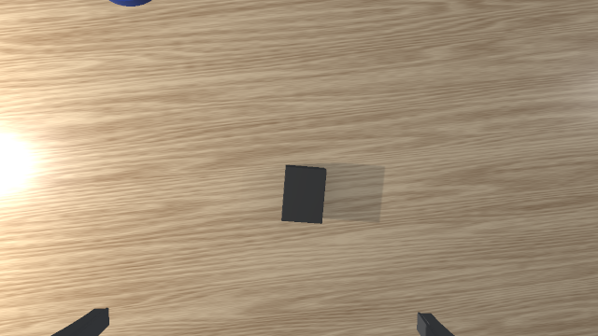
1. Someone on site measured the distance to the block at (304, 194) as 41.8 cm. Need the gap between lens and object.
41.8 cm.
